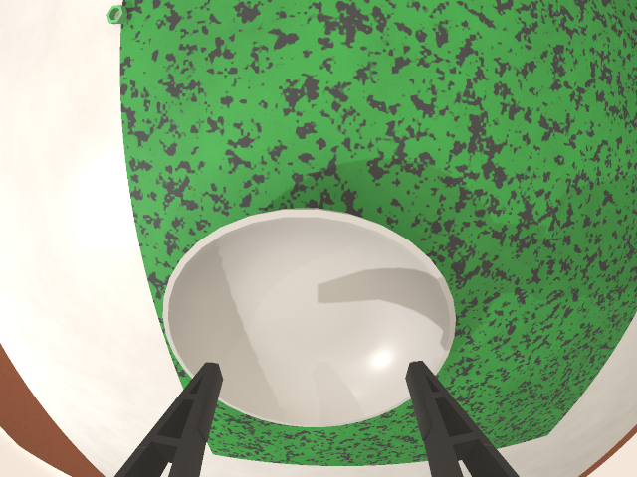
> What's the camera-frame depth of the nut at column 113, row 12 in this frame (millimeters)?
107 millimetres
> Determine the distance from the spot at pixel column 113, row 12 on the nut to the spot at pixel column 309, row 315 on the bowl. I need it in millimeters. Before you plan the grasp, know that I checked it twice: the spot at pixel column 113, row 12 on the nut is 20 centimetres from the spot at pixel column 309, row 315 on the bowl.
200 millimetres
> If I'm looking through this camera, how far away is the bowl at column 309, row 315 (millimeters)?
177 millimetres
